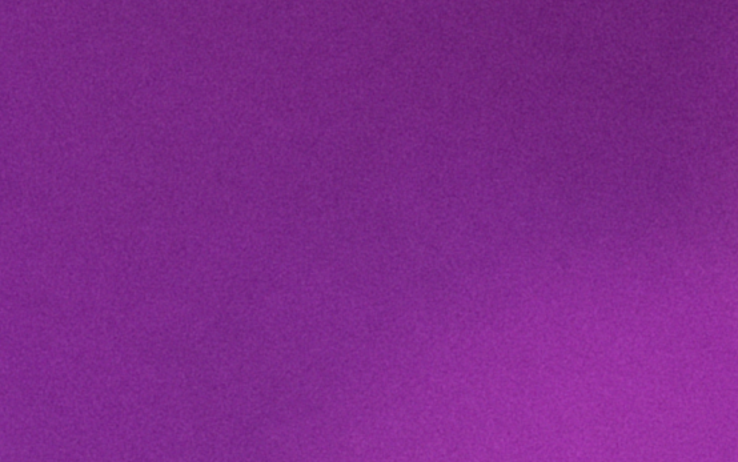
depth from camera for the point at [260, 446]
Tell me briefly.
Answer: The camera is 55.1 cm from the point at [260, 446].
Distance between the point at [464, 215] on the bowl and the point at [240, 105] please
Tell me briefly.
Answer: Roughly 3.1 cm in a straight line.
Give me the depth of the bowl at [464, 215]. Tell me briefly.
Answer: I'd say 57.9 cm.
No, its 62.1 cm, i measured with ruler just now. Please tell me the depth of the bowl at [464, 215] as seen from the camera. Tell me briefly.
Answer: 62.1 cm.
